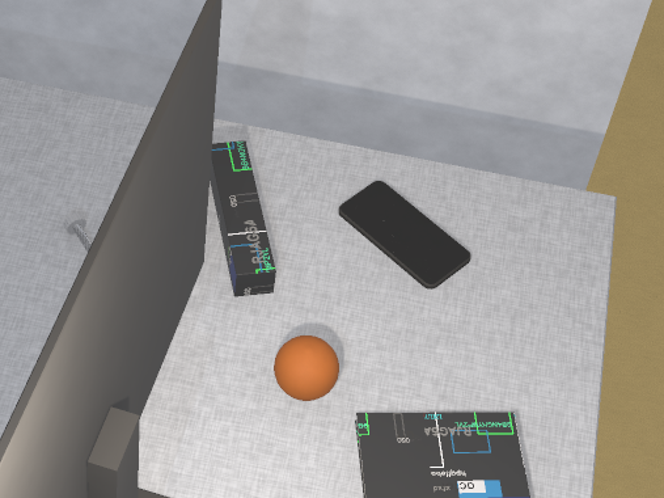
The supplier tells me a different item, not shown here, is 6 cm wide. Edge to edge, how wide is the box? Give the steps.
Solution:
Depth ≈ 177.1 cm
Edges: (218, 223), (262, 214)
Size in pixels = sqrt((262 - 218)^2 + (223 - 214)^2) = 45 px
Focal length ≈ 1620 px
Physical size = depth * size in pixels / focal length = 177.1 * 45 / 1620 = 4.9 cm
